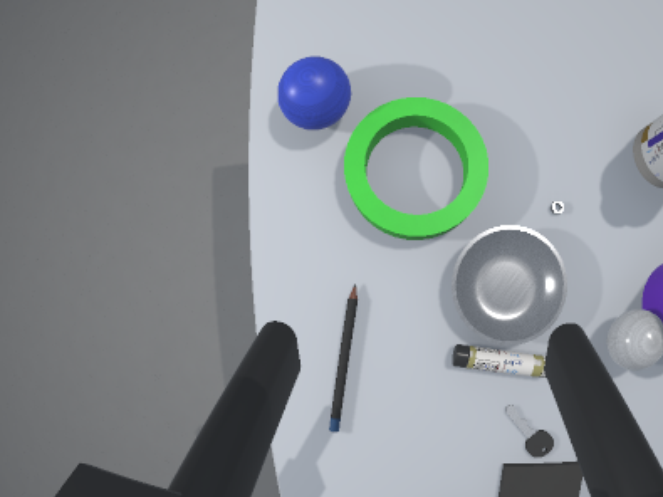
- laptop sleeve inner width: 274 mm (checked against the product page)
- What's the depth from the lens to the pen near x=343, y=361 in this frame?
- 316 mm.
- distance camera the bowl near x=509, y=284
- 308 mm.
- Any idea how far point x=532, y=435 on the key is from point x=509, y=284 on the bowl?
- 123 mm.
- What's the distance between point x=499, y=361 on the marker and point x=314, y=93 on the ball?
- 231 mm.
